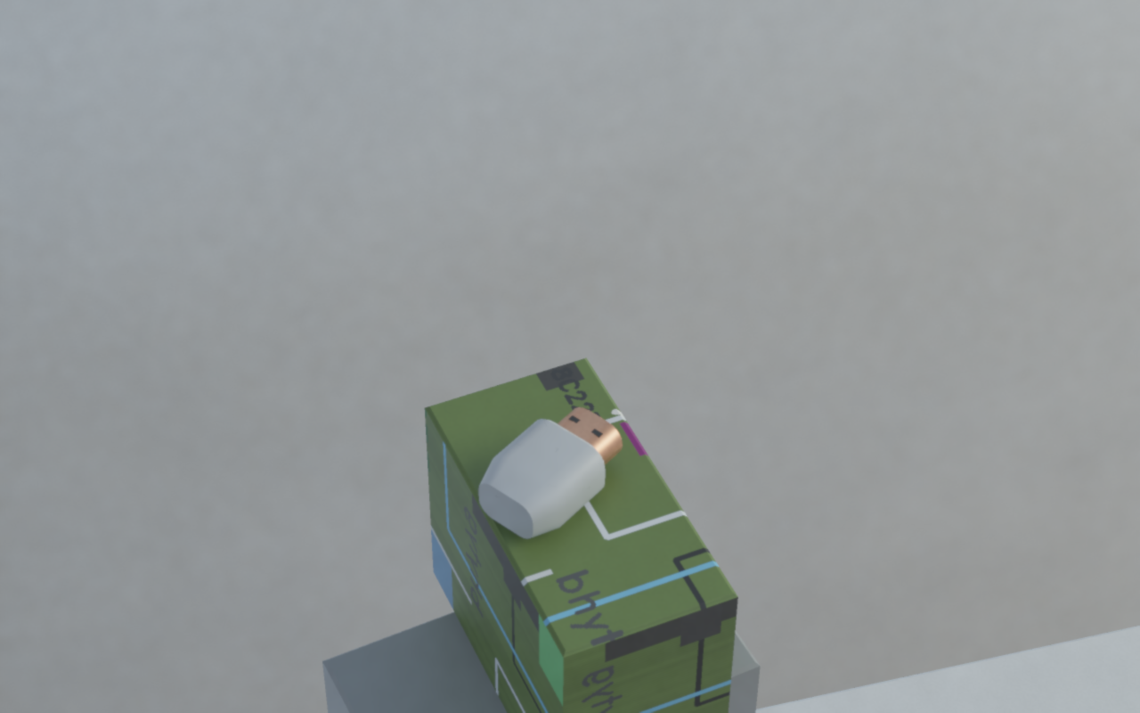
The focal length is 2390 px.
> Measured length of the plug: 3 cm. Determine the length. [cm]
3
